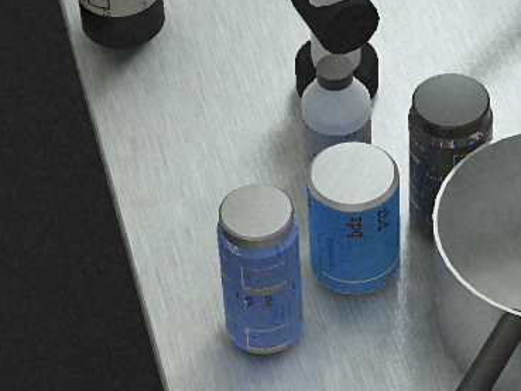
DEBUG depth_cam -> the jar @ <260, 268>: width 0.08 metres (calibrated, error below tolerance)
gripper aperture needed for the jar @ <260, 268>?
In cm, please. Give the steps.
Physical size ≈ 8.0 cm, as given
Answer: 8.0 cm
